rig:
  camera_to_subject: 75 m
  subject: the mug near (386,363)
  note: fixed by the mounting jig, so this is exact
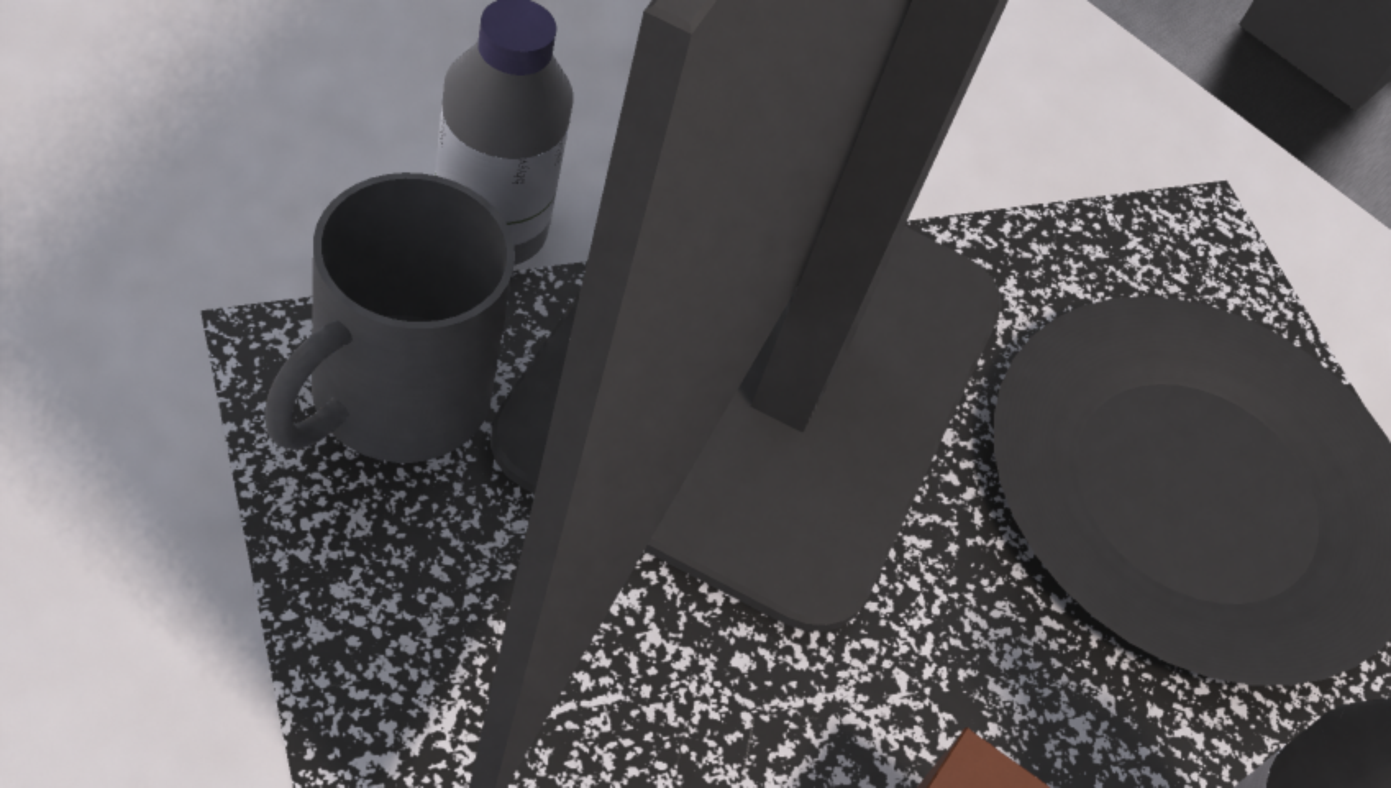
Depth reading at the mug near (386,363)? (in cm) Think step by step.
75 m can't be right, so I'll go by the picture.
True size: about 11.5 cm
Edge pixels: (369, 456), (417, 173)
Apparent size = sqrt((417 - 369)^2 + (456 - 173)^2) = 287 px
Focal length: about 1650 px
Distance from the camera = focal length * true size / apparent size = 1650 * 11.5 / 287 = 66.1 cm
